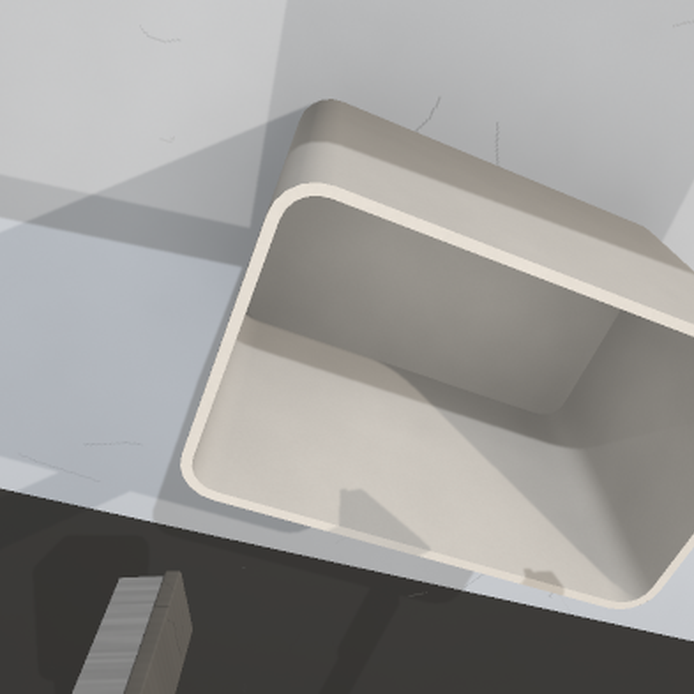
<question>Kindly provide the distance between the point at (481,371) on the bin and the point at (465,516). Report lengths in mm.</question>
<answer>Around 65 mm, point to point.</answer>
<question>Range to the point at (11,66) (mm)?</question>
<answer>Depth: 189 mm.</answer>
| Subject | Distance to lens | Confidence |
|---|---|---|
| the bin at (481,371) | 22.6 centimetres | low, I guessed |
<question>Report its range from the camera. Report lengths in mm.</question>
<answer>Maybe 230 mm.</answer>
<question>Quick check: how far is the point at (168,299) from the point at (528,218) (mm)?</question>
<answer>The distance is about 116 mm.</answer>
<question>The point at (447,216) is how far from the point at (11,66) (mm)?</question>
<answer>130 mm</answer>
